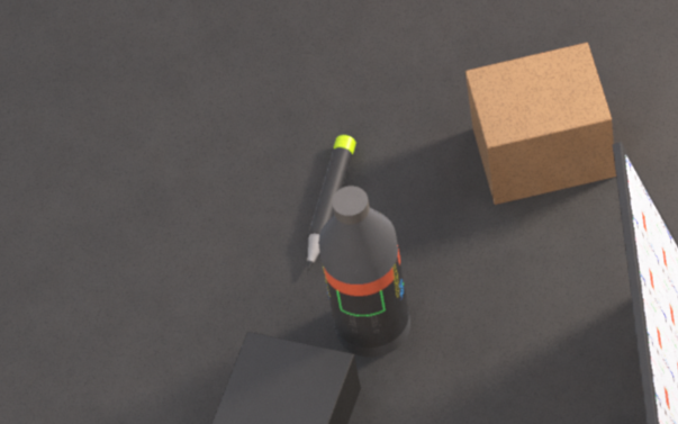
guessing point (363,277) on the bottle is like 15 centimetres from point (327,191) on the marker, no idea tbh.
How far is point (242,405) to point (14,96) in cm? 45 centimetres.
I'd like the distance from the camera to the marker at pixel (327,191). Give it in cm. 333 centimetres.
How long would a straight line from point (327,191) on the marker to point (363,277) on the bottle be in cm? 20 centimetres.
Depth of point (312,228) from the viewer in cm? 331 centimetres.
